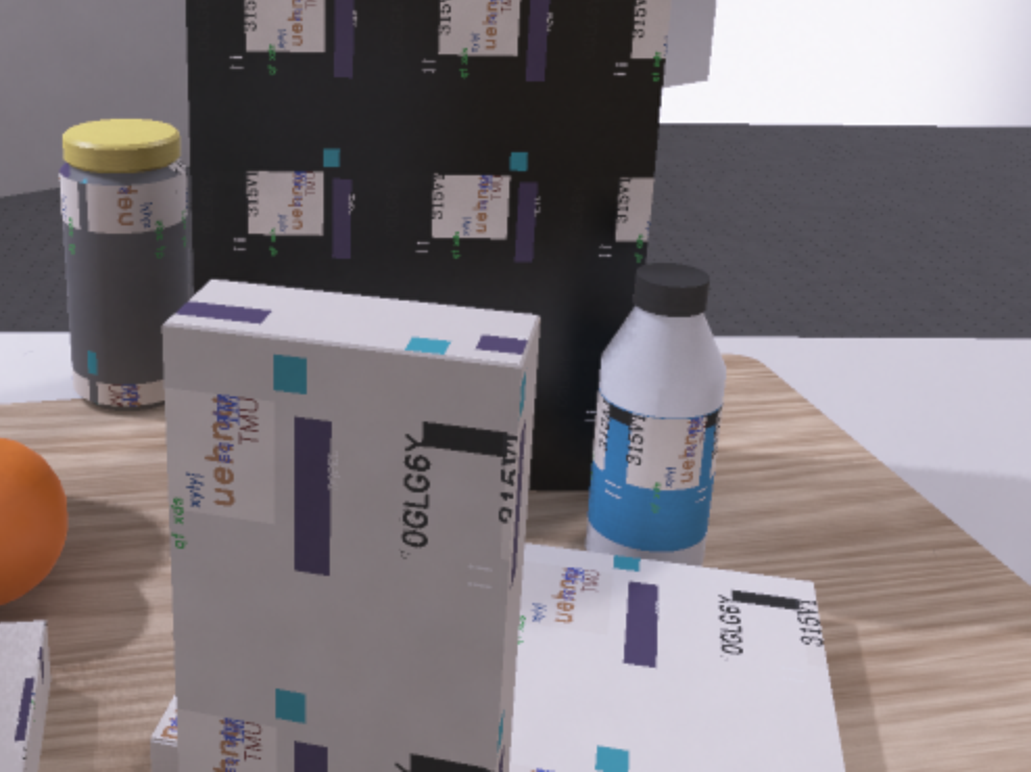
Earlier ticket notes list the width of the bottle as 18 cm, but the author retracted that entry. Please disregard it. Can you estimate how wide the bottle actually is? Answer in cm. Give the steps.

Distance ~ 54.8 cm
Opposite edges: (598, 405), (721, 418)
Apparent size = sqrt((721 - 598)**2 + (418 - 405)**2) = 124 px
Focal length ~ 1310 px
Actual size = distance * apparent size / focal length = 54.8 * 124 / 1310 = 5.2 cm
